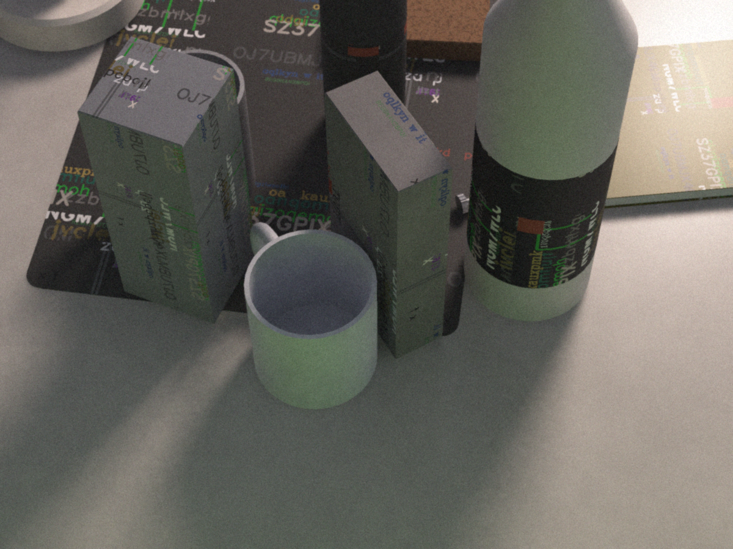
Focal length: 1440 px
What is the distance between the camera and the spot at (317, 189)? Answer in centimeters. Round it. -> about 105cm
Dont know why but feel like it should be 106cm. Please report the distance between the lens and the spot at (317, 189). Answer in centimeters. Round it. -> about 105cm
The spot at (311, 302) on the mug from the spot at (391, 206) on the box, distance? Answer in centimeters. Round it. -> about 17cm
